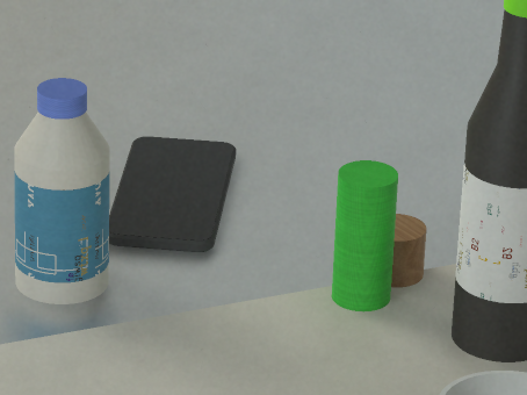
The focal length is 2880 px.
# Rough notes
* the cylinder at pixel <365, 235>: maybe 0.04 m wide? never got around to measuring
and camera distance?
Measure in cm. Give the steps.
Actual size ~ 3.5 cm
Opposite edges: (335, 234), (393, 237)
Apparent size = sqrt((393 - 335)**2 + (237 - 234)**2) = 58 px
Depth = focal length * actual size / apparent size = 2880 * 3.5 / 58 = 173.8 cm
